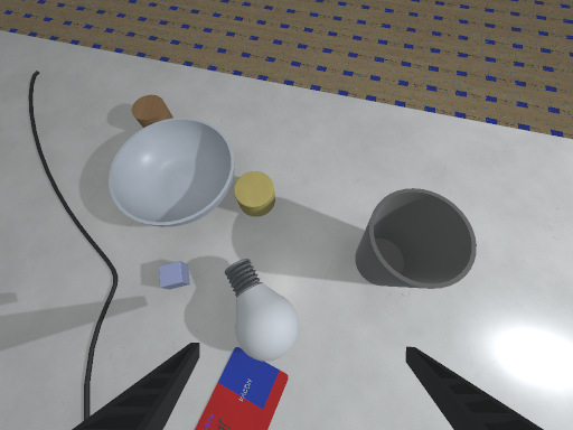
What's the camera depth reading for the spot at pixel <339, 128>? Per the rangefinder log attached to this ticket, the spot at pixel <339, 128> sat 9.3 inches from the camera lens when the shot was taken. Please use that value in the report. 9.3 inches
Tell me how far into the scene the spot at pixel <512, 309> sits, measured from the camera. 6.9 inches
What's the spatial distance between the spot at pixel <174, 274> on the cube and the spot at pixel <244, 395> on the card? 3.6 inches
